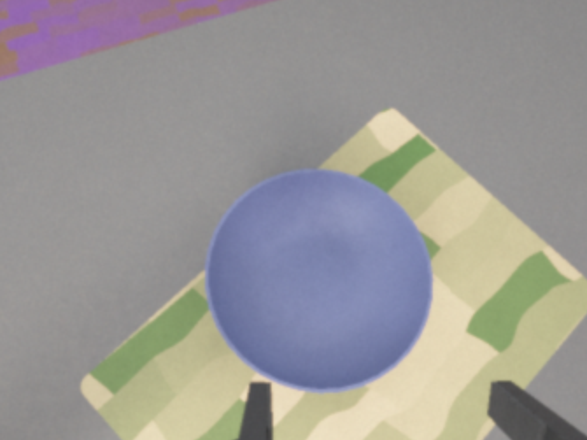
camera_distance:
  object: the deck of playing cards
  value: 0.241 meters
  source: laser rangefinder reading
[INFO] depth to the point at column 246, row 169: 0.407 meters
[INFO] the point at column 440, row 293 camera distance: 0.384 meters
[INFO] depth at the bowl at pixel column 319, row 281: 0.371 meters
